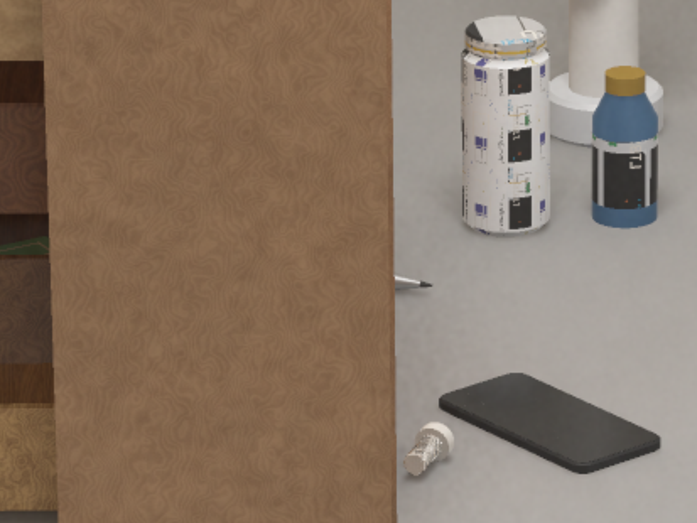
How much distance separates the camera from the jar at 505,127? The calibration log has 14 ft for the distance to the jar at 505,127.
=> 14 ft from the camera.
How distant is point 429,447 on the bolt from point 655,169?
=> 1.5 ft
